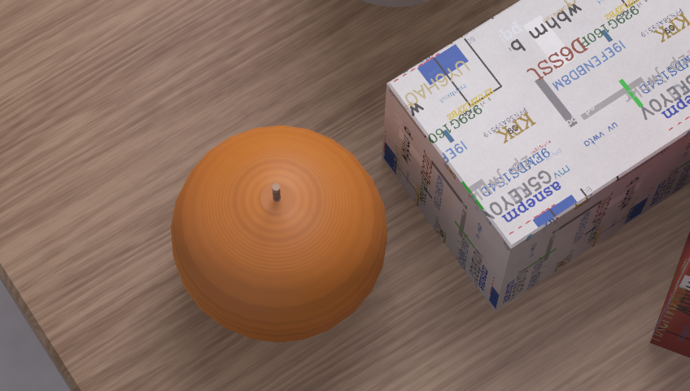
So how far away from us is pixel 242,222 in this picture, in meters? 0.643
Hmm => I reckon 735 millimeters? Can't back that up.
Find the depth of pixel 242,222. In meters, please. 0.643
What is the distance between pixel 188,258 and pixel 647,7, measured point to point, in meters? 0.177
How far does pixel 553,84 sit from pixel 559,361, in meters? 0.102
